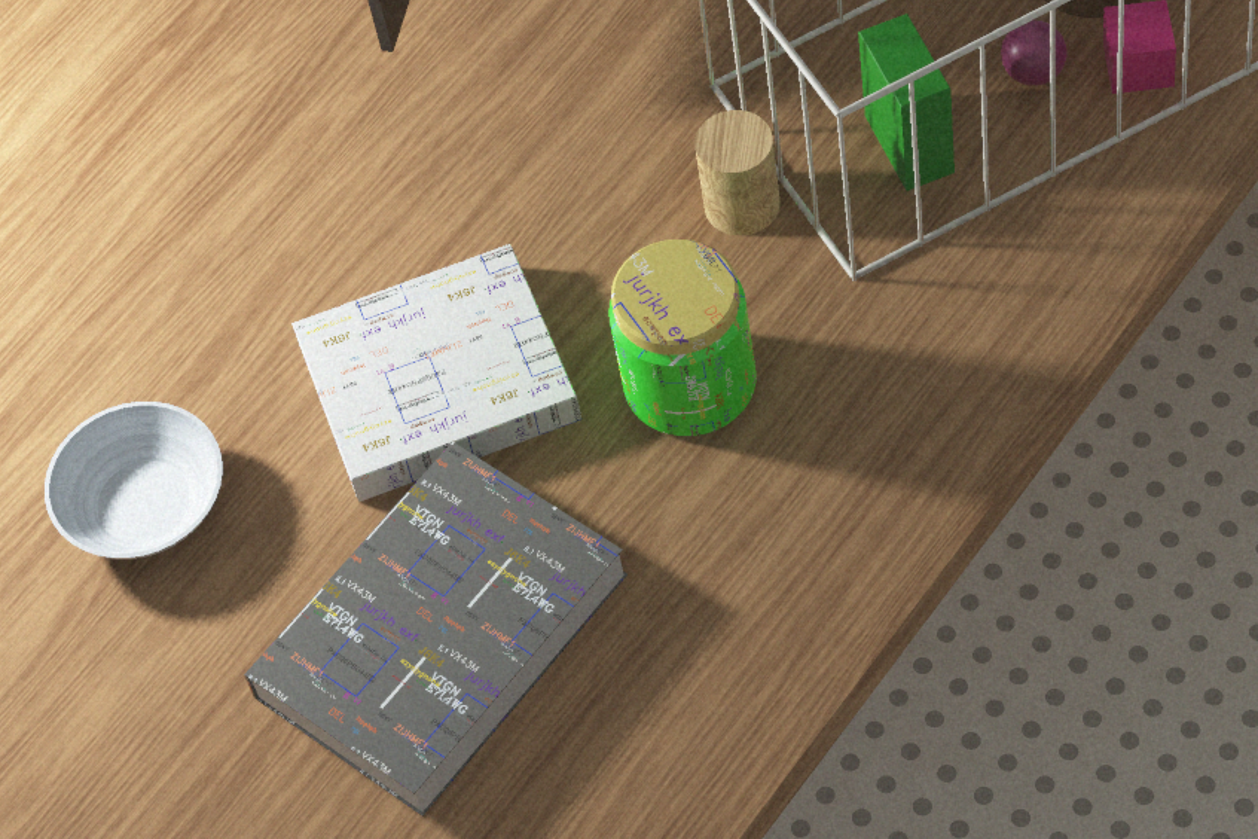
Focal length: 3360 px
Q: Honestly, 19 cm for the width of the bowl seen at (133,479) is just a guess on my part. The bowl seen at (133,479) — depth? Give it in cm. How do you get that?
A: Physical span ≈ 11.0 cm
Edges: (46, 480), (220, 480)
Span in pixels = 220 - 46 = 174 px
Depth = focal length · physical span / span in pixels = 3360 · 11.0 / 174 = 212.4 cm
